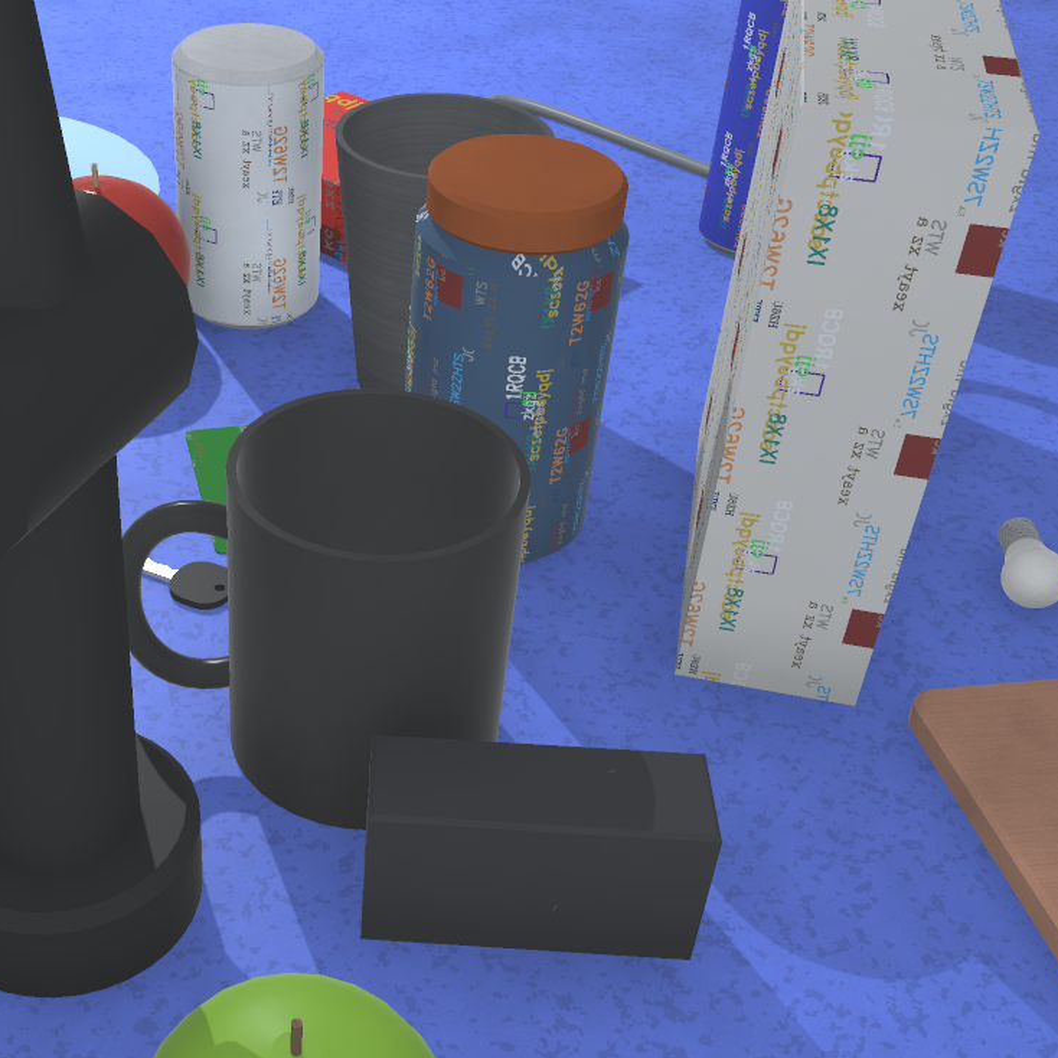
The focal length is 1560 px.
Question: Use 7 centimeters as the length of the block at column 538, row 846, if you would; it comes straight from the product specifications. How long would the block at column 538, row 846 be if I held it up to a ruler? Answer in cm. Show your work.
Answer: Physical span: about 7.0 cm (your figure)
No estimate is needed, so the answer is 7.0 cm.
